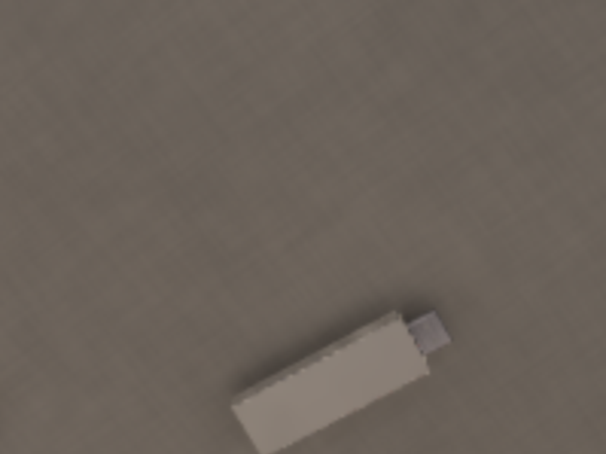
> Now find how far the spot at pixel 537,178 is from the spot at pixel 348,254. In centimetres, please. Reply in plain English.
Estimated: 4.2 centimeters.
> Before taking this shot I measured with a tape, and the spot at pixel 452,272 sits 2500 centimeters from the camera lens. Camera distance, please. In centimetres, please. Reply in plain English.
Roughly 33 centimeters. The 2500 centimeters figure must have the wrong number or unit.
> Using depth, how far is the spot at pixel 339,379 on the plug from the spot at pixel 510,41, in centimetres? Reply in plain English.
That's roughly 7.8 centimeters.
